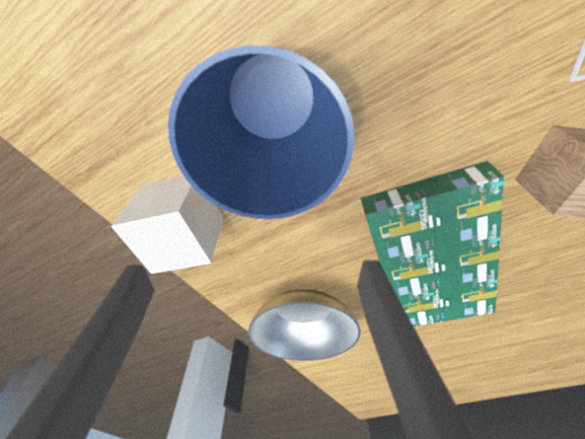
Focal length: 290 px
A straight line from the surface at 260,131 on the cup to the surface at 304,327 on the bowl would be 264 millimeters long.
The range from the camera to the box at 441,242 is 256 millimeters.
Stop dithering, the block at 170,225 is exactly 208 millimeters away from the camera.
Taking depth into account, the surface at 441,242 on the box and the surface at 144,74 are 262 millimeters apart.
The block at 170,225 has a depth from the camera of 208 millimeters.
